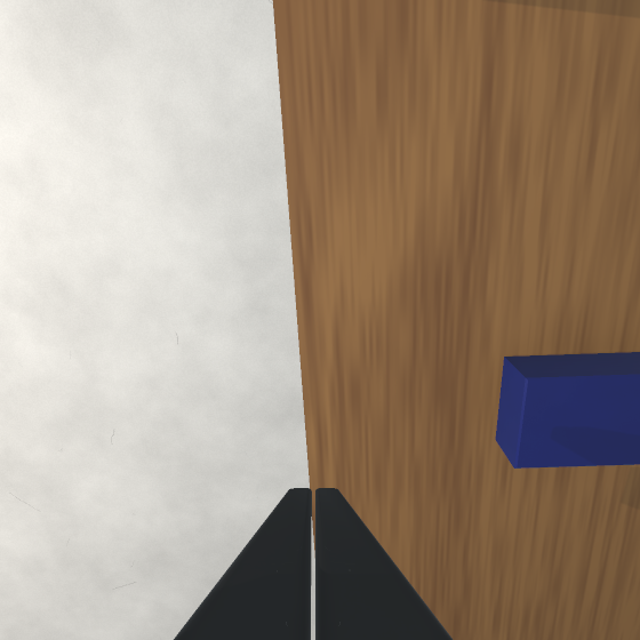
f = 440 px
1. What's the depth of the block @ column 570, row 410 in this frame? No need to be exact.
about 24 cm
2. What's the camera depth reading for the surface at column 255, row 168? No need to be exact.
about 23 cm
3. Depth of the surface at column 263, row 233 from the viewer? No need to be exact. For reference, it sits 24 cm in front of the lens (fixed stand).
24 cm
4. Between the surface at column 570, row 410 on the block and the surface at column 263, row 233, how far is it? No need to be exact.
about 19 cm
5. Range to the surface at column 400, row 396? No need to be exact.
about 27 cm
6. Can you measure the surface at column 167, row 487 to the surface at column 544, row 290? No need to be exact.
about 27 cm
